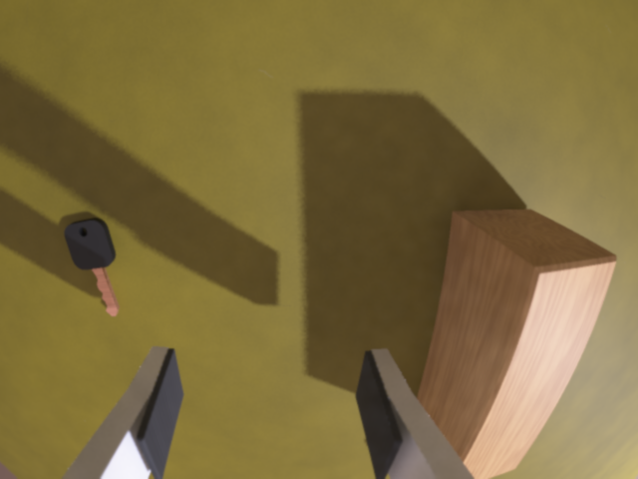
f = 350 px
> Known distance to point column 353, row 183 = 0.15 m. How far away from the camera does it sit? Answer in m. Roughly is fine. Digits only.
0.15
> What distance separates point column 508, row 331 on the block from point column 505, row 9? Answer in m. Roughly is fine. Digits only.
0.15
